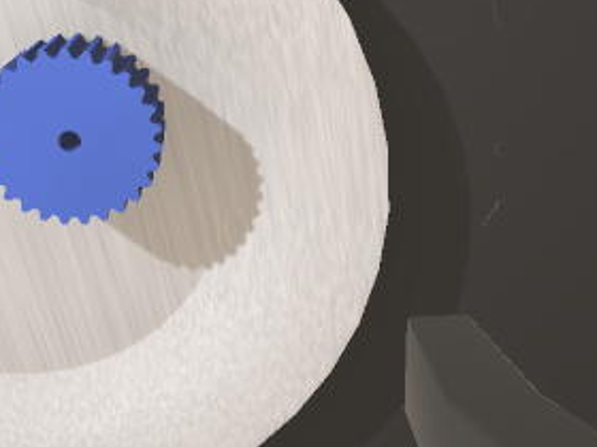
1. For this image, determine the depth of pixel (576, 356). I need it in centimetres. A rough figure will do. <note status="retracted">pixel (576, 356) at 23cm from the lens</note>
~25cm
